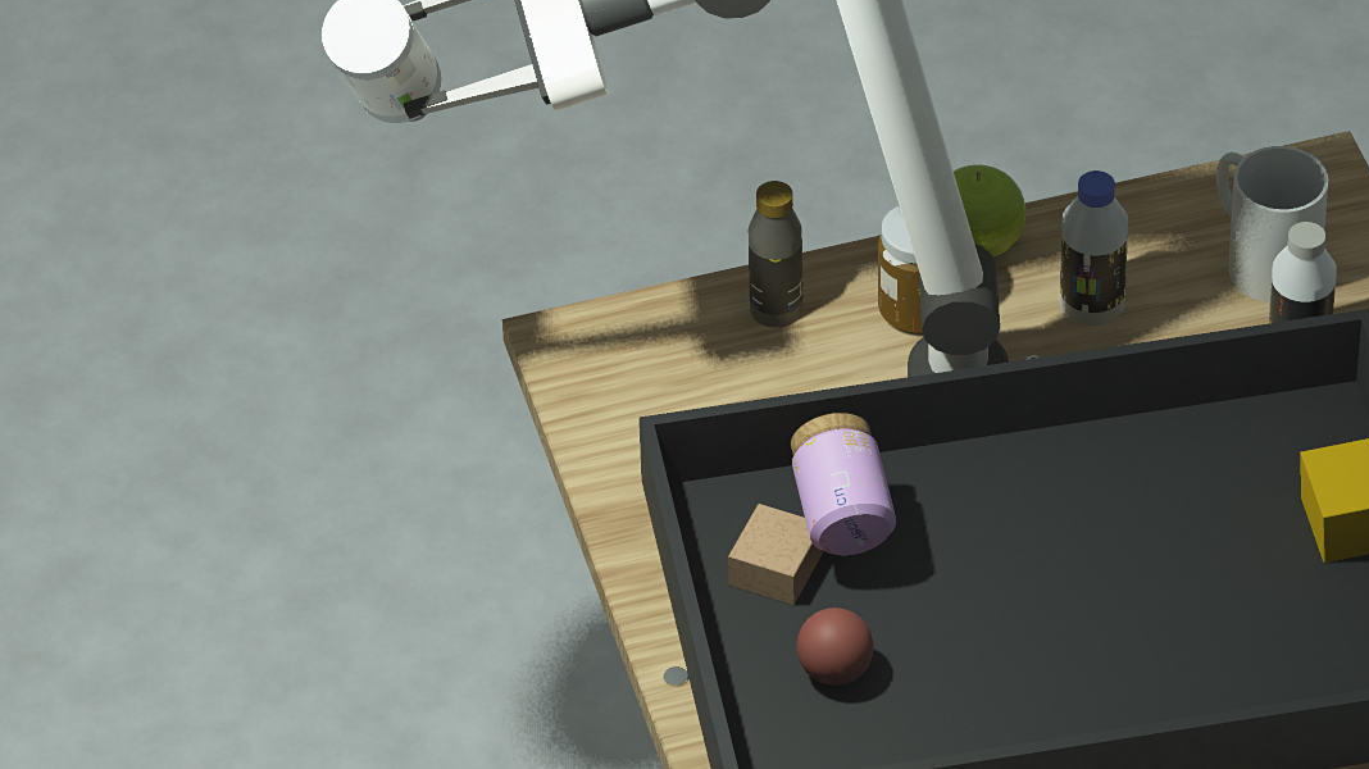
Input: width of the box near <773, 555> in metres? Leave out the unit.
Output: 0.06
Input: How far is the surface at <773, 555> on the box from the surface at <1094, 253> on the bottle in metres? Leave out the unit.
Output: 0.39
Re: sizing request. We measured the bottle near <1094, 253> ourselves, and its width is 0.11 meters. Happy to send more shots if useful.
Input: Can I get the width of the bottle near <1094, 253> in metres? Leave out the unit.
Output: 0.11
